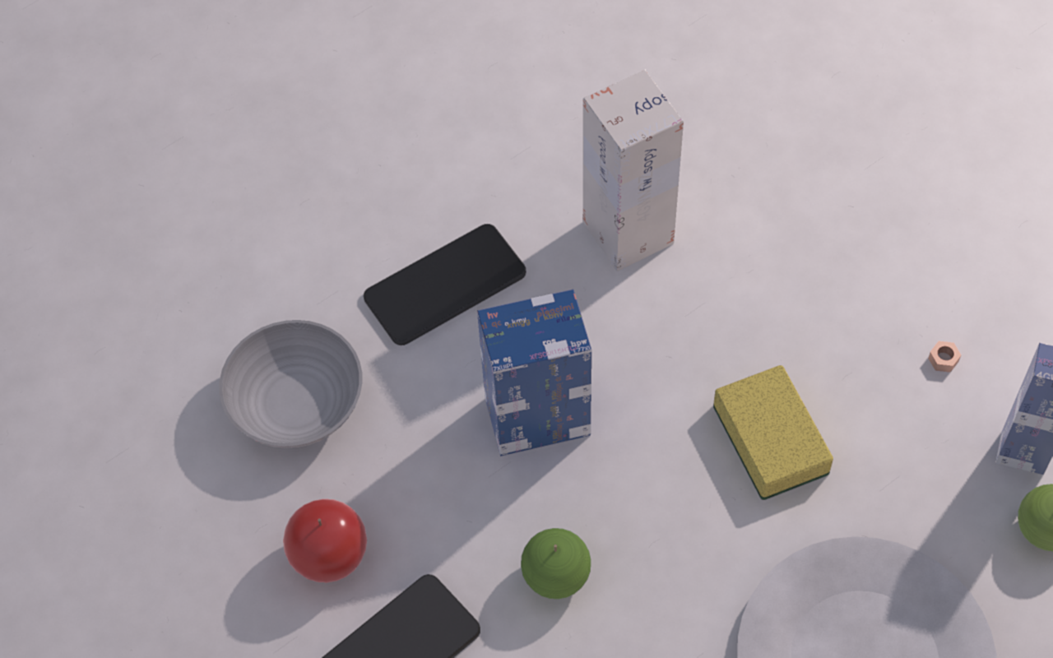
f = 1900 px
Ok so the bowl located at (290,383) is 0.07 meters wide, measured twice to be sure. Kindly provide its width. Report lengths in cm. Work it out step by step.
Physical size ≈ 7.0 cm (from the question)
Answer: 7.0 cm
